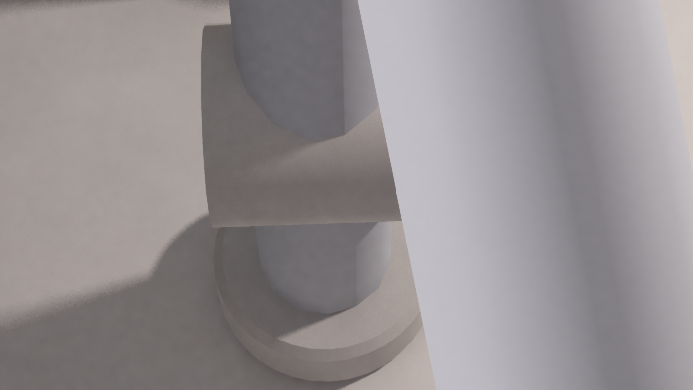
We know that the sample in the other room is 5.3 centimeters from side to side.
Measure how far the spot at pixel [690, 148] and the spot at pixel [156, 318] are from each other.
Just about 25.5 centimeters.
